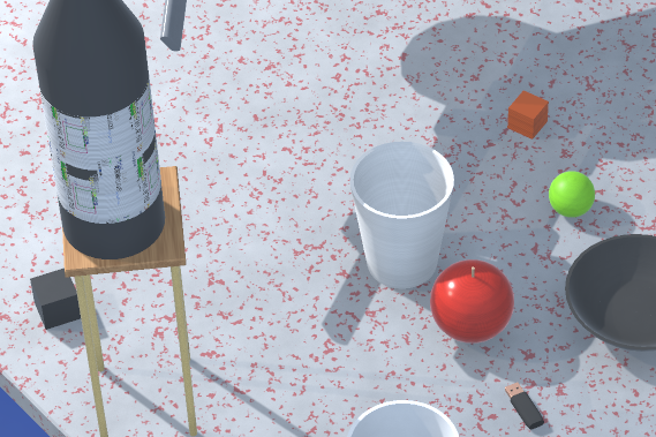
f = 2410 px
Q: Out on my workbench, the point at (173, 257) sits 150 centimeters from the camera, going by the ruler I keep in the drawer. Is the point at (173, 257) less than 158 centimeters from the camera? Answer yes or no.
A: yes
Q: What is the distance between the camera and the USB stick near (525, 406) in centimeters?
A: 165 centimeters
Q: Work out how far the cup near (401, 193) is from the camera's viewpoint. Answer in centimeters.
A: 173 centimeters
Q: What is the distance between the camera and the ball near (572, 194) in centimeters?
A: 174 centimeters
